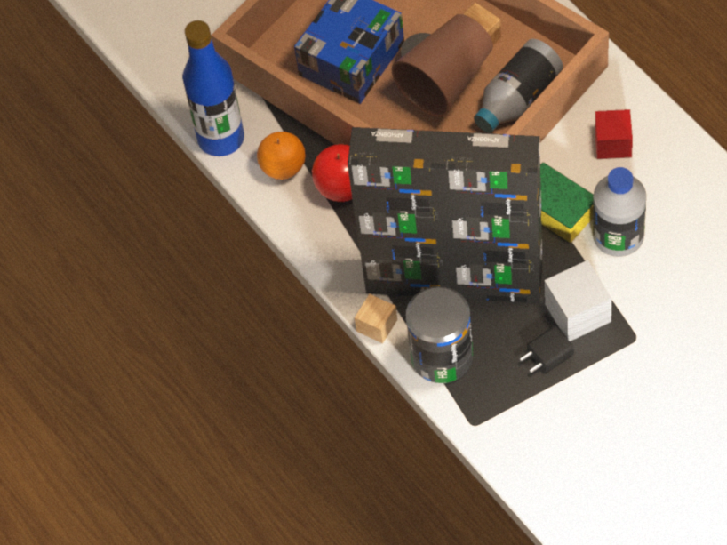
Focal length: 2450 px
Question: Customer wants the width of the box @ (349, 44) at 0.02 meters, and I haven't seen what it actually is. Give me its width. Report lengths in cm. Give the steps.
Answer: Depth ~ 310.1 cm
Edge pixels: (314, 18), (385, 69)
Size in pixels = sqrt((385 - 314)**2 + (69 - 18)**2) = 87 px
Physical size = depth * size in pixels / focal length = 310.1 * 87 / 2450 = 11.0 cm
